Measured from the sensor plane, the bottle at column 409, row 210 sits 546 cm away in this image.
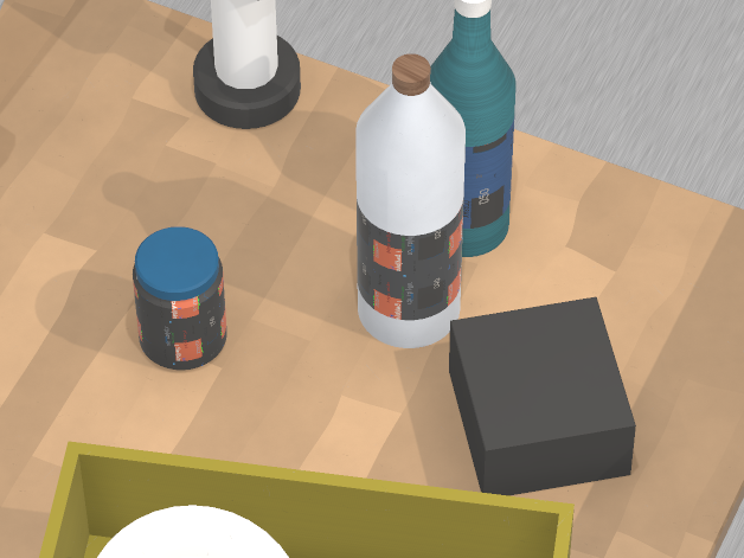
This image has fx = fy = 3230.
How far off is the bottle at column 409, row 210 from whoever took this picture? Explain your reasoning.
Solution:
Distance ≈ 546.0 cm (from the question)
Answer: 546.0 cm
